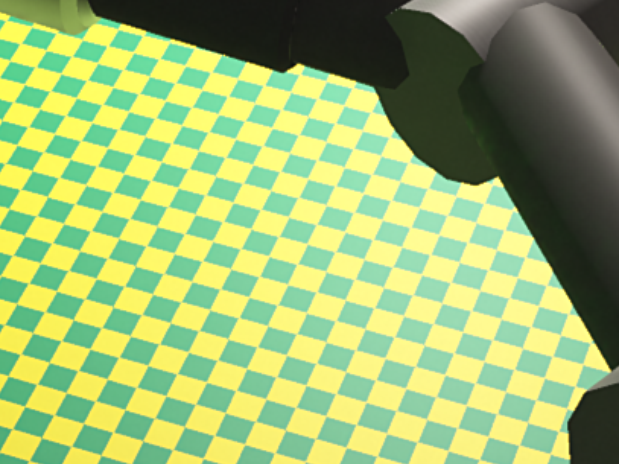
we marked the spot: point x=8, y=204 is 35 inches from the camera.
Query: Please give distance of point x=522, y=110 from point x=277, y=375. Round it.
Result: It comes to 8 inches.
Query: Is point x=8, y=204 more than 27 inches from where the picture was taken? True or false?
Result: true
